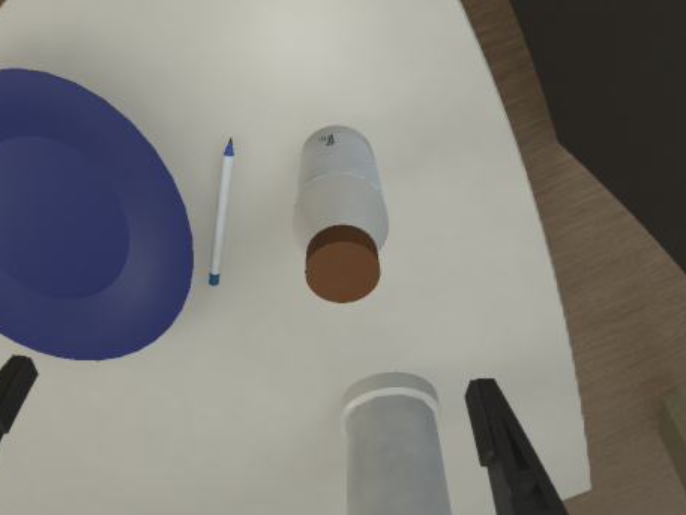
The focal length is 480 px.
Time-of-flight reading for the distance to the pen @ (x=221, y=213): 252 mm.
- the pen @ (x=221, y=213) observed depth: 252 mm.
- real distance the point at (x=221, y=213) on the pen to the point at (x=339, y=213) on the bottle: 106 mm.
